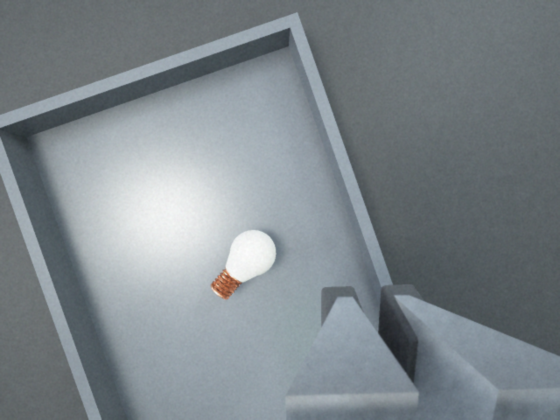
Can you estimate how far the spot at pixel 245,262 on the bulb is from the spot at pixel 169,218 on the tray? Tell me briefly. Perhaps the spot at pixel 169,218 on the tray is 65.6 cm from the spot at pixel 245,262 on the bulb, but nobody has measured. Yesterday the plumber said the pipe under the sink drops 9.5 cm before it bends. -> About 5.1 cm, straight-line.
